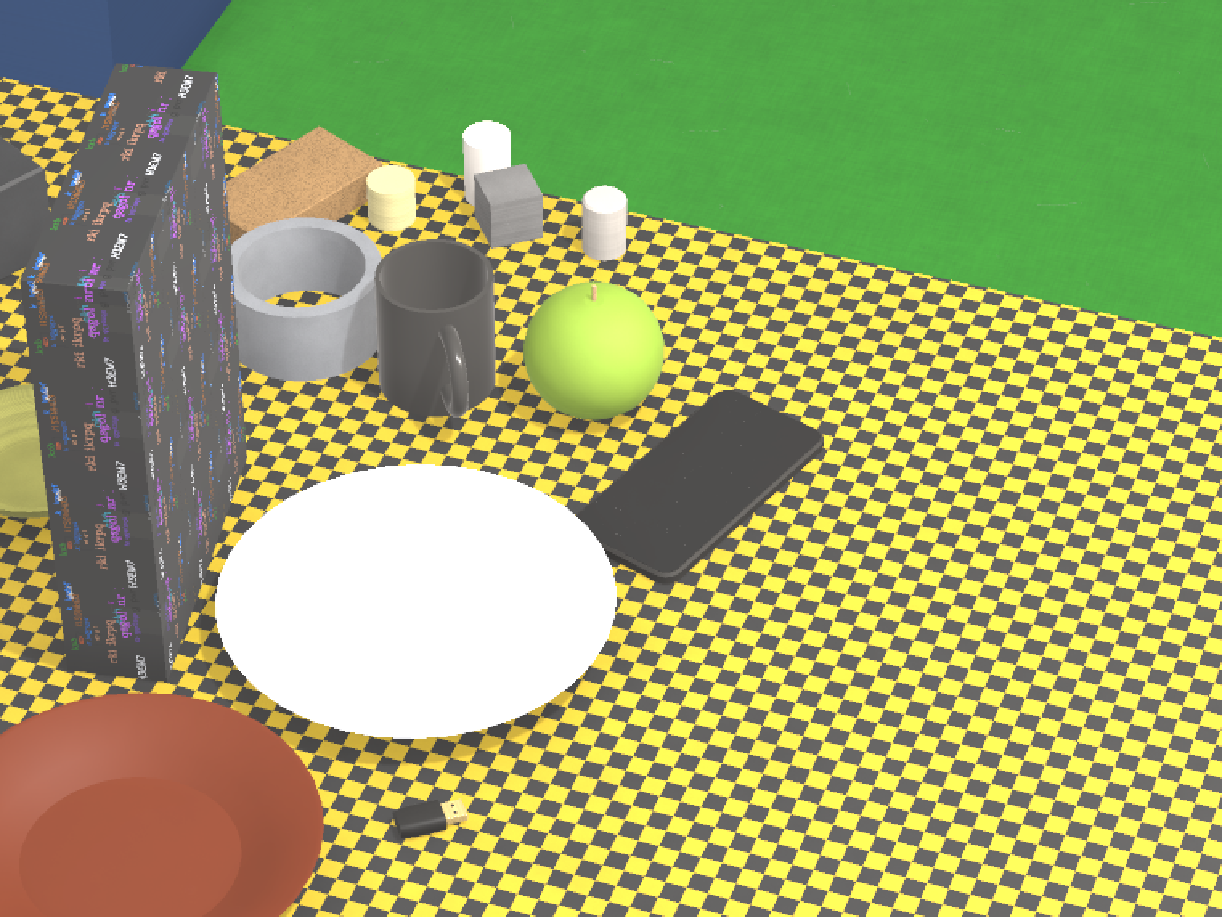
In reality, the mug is 7cm wide.
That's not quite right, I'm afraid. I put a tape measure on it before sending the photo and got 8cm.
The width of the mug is 8cm.
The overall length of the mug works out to 12cm.
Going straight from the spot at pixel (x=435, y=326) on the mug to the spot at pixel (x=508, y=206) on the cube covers 21cm.
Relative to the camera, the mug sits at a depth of 270cm.
